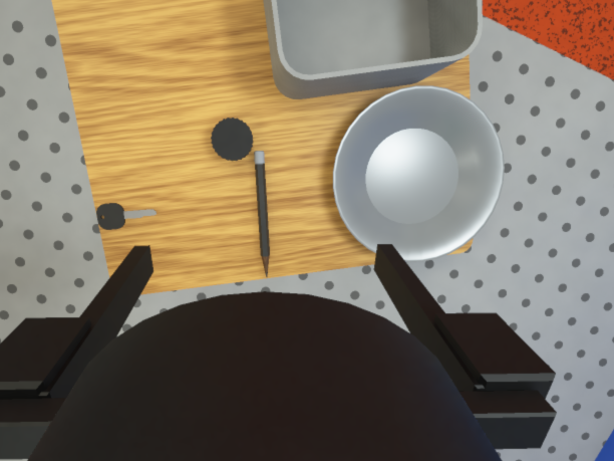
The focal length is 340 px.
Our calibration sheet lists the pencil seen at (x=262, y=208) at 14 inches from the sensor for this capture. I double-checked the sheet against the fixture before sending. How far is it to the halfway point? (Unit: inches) That comes to 7 inches.
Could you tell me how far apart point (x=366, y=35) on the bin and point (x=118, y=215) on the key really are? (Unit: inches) Straight line: 12.2 inches.
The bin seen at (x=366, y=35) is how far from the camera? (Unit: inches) It's 13.7 inches away.
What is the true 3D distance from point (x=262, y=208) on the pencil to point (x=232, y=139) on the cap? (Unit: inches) I get 3 inches.
